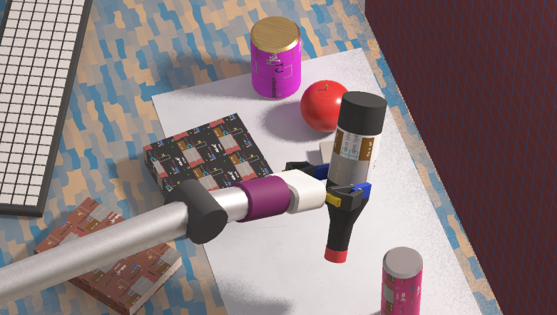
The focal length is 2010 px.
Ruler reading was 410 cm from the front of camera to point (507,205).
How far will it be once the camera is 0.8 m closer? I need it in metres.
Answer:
3.3 m.
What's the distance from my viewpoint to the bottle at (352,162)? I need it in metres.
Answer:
3.13 m.
